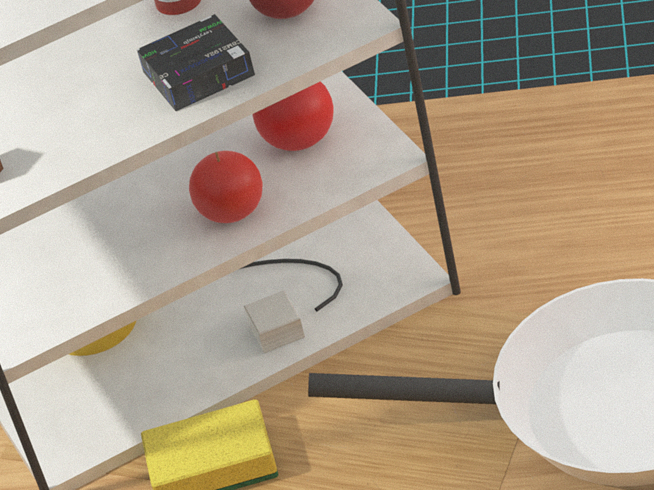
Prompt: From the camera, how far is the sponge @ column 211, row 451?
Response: approximately 6.7 feet

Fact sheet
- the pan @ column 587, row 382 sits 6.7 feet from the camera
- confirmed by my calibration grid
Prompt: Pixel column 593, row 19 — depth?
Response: approximately 12.3 feet

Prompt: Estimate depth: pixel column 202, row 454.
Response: approximately 6.6 feet

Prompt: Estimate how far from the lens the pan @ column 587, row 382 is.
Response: 6.7 feet

